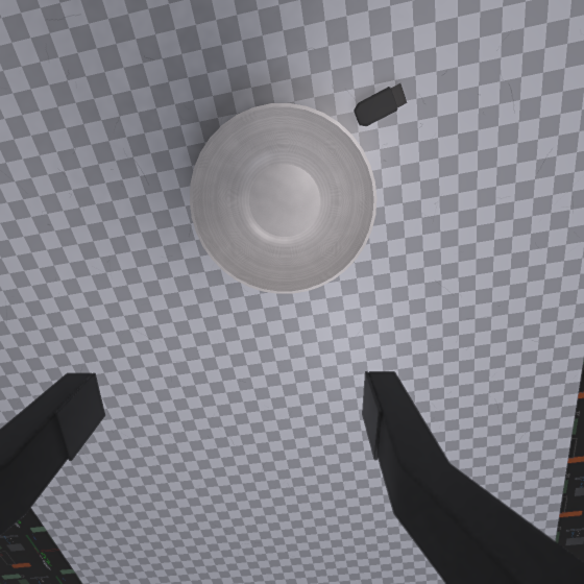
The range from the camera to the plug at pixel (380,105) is 34.8 centimetres.
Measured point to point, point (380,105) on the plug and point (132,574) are 89.3 centimetres apart.
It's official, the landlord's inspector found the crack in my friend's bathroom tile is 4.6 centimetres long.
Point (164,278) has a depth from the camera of 44.1 centimetres.
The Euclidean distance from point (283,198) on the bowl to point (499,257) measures 26.4 centimetres.
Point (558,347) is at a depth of 46.5 centimetres.
